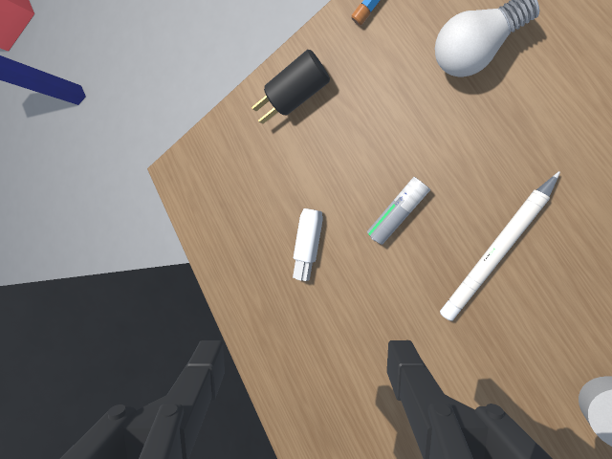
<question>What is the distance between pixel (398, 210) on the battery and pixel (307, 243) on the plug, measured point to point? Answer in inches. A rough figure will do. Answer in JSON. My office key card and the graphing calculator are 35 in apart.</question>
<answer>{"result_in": 3}</answer>
